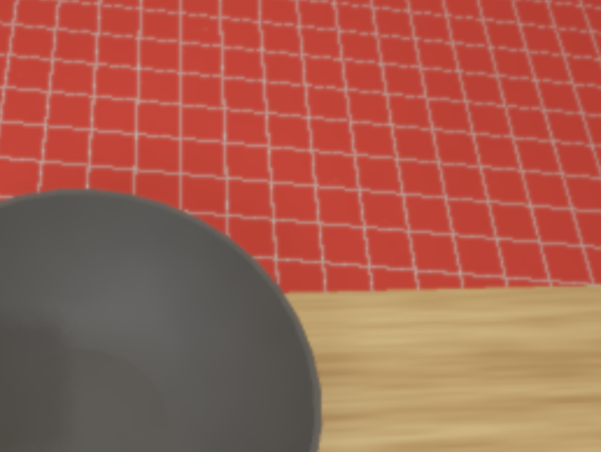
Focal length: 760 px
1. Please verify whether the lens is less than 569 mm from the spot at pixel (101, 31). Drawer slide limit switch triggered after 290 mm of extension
Yes
